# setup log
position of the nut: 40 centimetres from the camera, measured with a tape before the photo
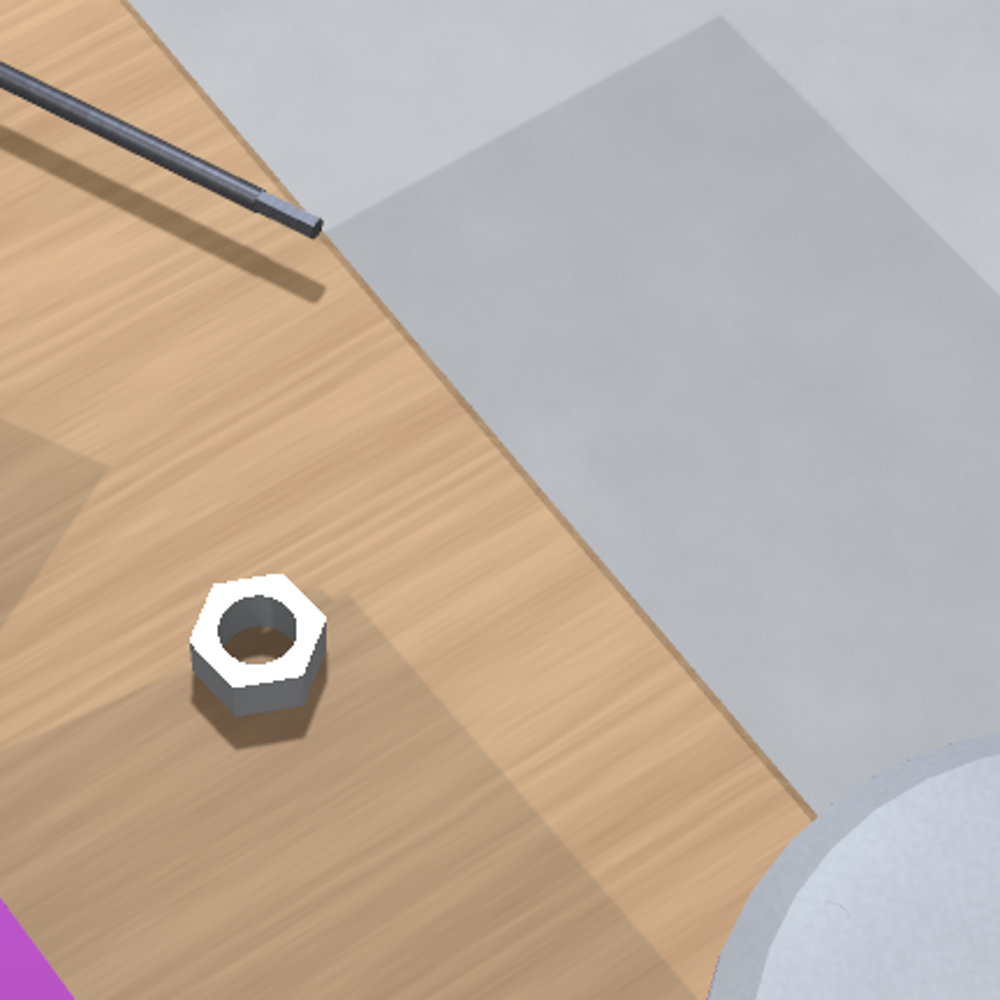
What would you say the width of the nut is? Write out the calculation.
Distance from the camera = 40.0 cm (given)
Edges: (191, 656), (325, 633)
Size in the image = sqrt((325 - 191)^2 + (656 - 633)^2) = 136 px
Focal length: about 2990 px
Actual size = distance from the camera * size in the image / focal length = 40.0 * 136 / 2990 = 1.8 cm
